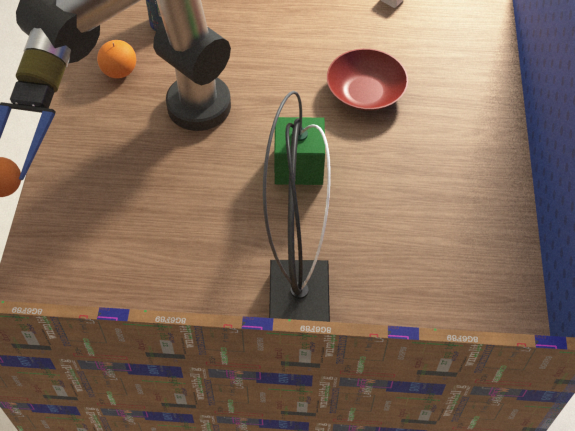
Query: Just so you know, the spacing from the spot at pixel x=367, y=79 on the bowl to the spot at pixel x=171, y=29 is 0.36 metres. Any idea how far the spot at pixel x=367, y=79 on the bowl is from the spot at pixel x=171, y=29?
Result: 0.36 metres
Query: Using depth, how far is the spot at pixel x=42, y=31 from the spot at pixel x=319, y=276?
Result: Roughly 0.49 metres
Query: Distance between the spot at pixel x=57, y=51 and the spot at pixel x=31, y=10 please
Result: Roughly 0.07 metres
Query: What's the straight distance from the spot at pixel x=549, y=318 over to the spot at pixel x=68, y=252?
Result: Roughly 0.67 metres
